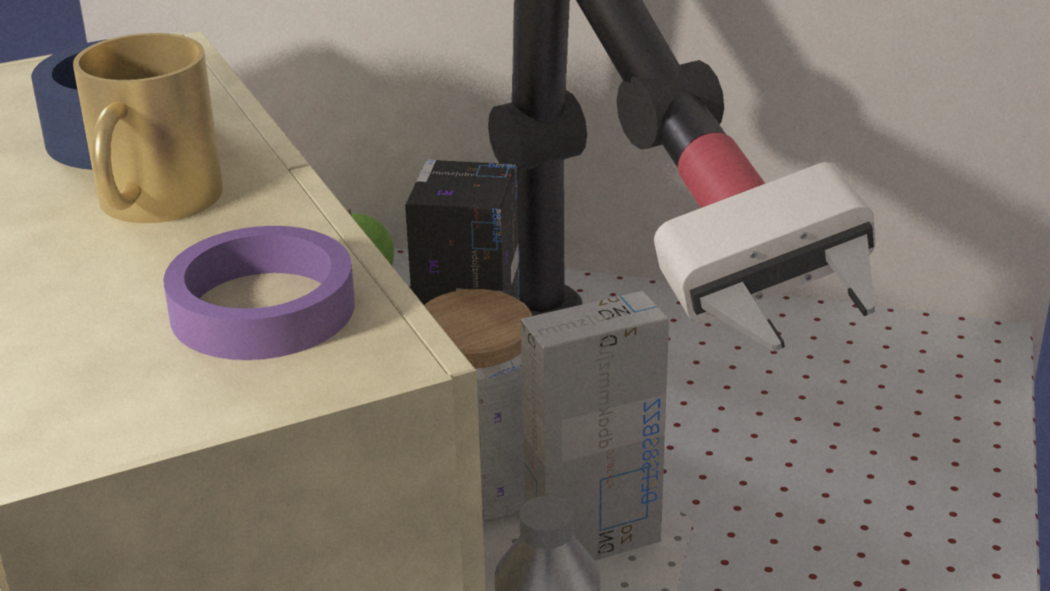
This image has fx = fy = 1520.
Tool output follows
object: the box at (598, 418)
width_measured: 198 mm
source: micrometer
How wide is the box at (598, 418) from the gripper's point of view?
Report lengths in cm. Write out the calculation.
True size = 19.8 cm, as given
So the width is 19.8 cm.
